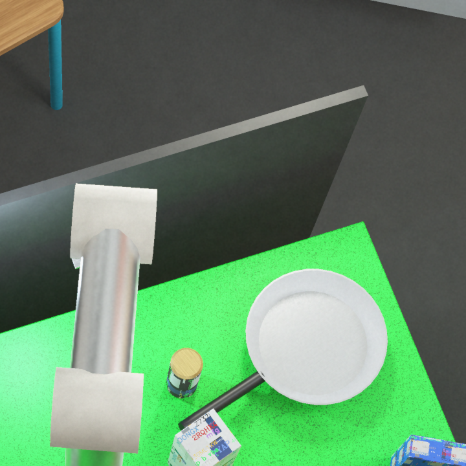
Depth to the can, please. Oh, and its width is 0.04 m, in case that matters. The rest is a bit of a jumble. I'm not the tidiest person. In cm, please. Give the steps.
True span = 4.0 cm (as stated)
Edges: (169, 369), (199, 376)
Apparent span = √((199 - 169)² + (376 - 369)²) = 31 px
Focal length ≈ 1520 px
Distance from the camera = focal length · true span / apparent span = 1520 · 4.0 / 31 = 196.1 cm
